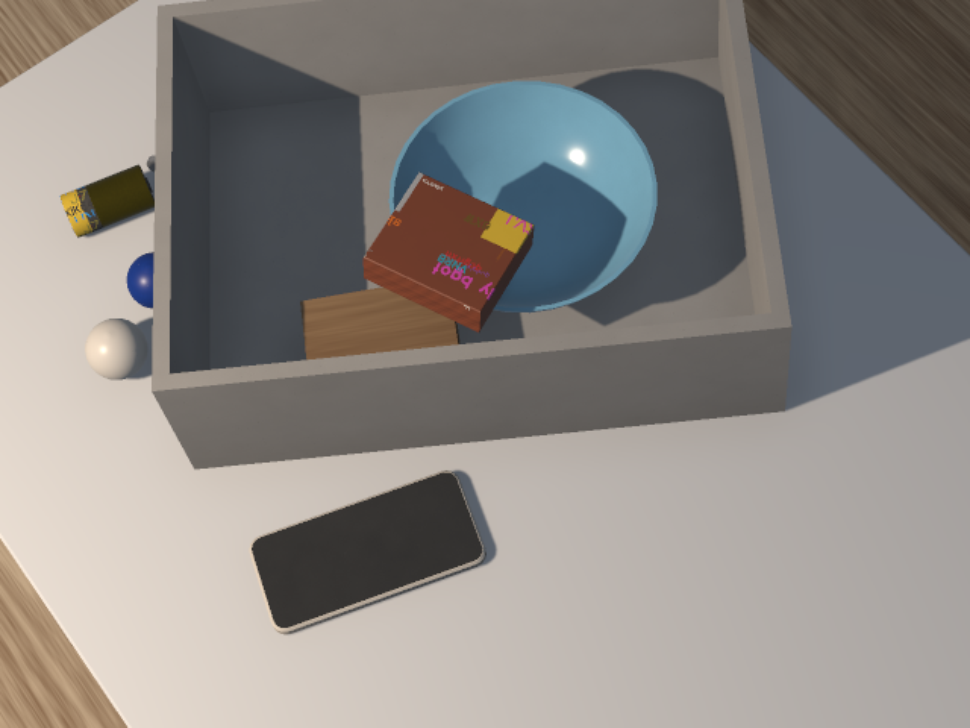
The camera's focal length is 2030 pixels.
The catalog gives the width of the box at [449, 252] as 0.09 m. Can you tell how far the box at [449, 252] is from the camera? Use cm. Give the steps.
True span ~ 9.0 cm (your figure)
Endpoints: (387, 222), (509, 280)
Span in the image = sqrt((509 - 387)**2 + (280 - 222)**2) = 135 px
Distance = focal length * true span / span in the image = 2030 * 9.0 / 135 = 135.3 cm
